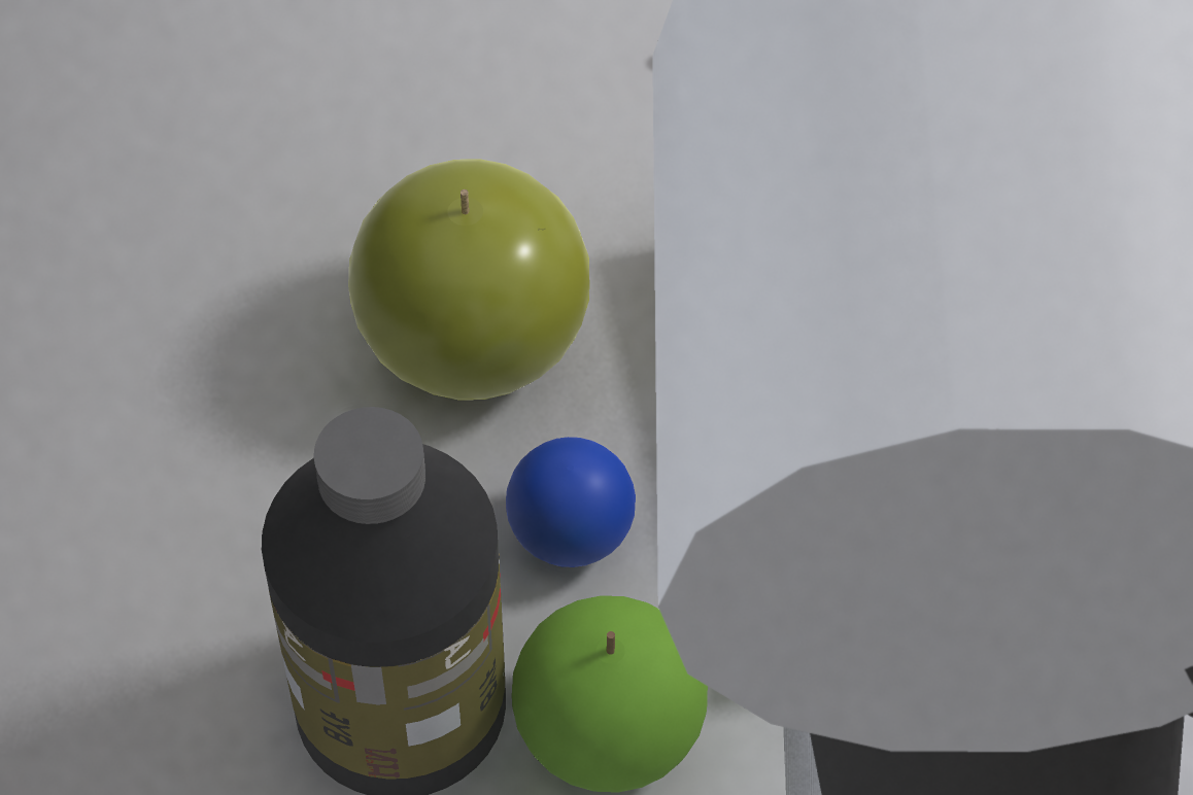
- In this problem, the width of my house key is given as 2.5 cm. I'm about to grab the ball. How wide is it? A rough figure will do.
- 4 cm.
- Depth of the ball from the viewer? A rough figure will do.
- 82 cm.
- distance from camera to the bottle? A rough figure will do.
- 71 cm.
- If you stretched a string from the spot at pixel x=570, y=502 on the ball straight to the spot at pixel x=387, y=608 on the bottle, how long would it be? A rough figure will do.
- 12 cm.
